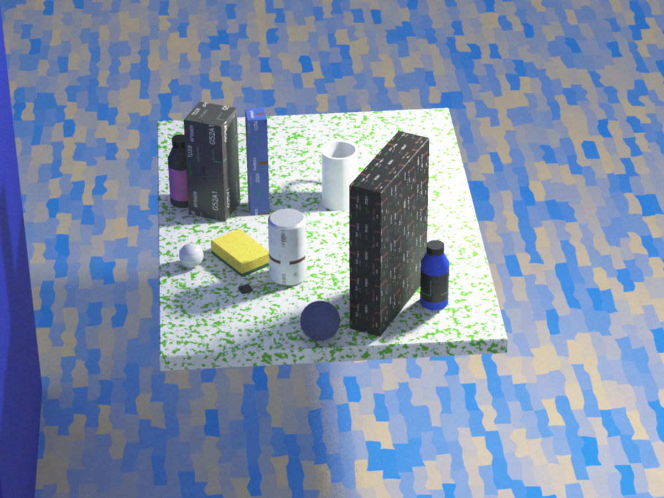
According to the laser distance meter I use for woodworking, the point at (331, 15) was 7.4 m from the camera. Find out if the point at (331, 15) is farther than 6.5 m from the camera Yes.
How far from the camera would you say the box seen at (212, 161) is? 4.6 m.
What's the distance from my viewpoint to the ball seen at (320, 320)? 4.2 m.
